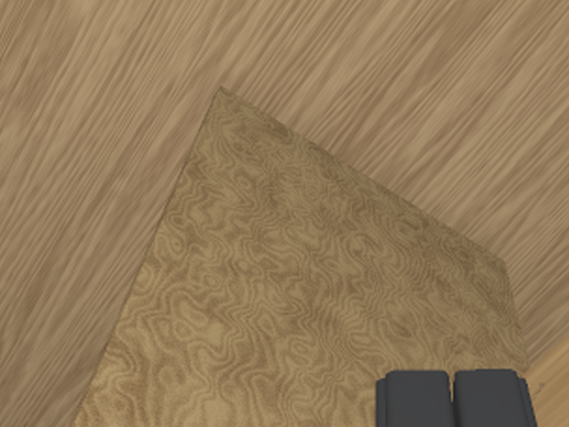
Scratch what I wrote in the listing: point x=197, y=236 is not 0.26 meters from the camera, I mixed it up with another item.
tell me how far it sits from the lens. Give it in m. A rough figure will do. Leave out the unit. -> 0.84
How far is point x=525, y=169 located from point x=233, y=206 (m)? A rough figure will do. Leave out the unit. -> 0.47
